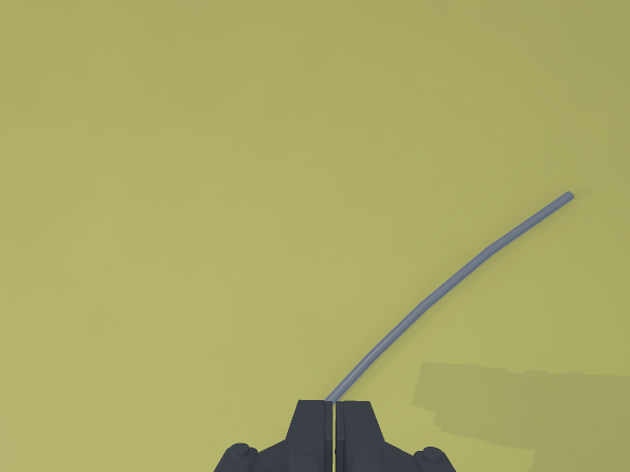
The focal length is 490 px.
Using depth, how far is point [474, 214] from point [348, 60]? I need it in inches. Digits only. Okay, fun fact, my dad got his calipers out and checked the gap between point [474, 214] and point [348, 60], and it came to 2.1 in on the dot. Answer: 2.1
